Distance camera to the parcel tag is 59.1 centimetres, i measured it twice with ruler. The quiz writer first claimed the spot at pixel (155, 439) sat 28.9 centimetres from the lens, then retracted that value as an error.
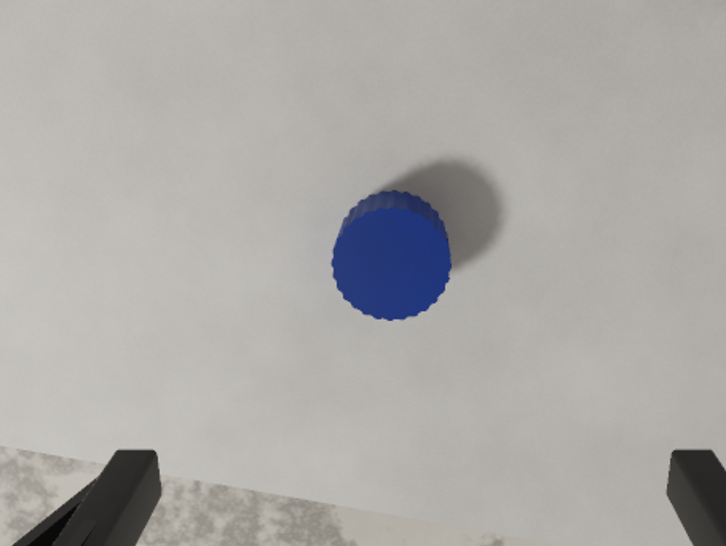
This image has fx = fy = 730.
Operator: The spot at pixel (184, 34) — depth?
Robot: 24.6 centimetres
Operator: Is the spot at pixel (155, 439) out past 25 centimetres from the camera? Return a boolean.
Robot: true
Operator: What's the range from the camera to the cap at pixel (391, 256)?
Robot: 24.1 centimetres
